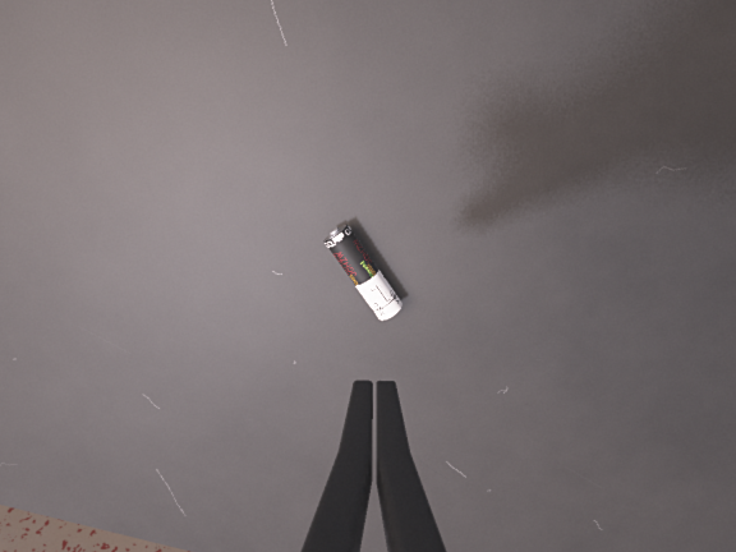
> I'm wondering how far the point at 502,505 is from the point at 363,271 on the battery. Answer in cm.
Approx. 19.4 cm.
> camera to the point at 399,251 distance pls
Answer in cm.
Approx. 20.3 cm.
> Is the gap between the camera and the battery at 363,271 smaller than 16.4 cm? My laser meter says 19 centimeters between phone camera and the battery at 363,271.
Nope.
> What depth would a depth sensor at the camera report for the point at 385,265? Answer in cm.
Approx. 20.3 cm.
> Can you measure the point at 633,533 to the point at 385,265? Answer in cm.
Approx. 25.2 cm.
